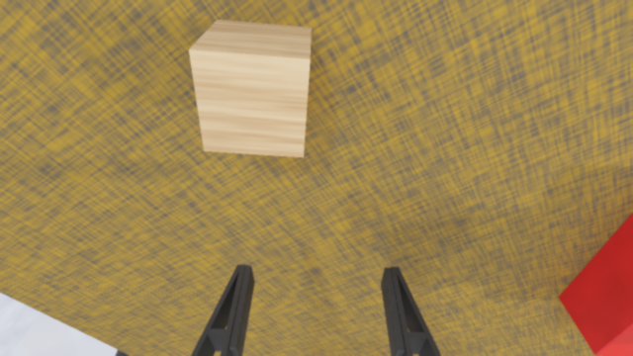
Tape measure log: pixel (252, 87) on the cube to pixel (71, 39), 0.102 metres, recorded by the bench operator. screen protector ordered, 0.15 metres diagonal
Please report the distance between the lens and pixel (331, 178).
0.213 metres from the camera.
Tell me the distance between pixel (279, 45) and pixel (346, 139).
I get 0.077 metres.
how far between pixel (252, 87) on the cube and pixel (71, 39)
It comes to 0.102 metres.
